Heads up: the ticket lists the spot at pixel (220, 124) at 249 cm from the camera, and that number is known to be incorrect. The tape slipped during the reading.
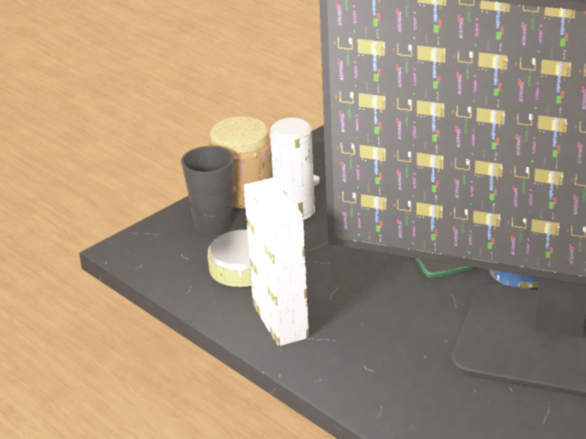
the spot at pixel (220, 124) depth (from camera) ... 186 cm
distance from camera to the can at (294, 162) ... 178 cm
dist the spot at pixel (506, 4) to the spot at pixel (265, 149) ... 53 cm
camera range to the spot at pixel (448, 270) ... 172 cm
